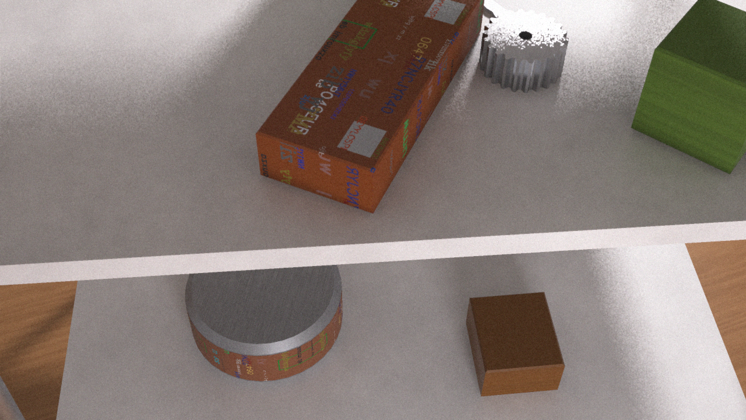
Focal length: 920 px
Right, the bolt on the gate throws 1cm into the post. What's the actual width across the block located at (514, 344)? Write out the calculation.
Depth ~ 49.4 cm
Opposite edges: (471, 347), (557, 339)
Size in pixels = sqrt((557 - 471)**2 + (347 - 339)**2) = 86 px
Real size = depth * size in pixels / focal length = 49.4 * 86 / 920 = 4.6 cm
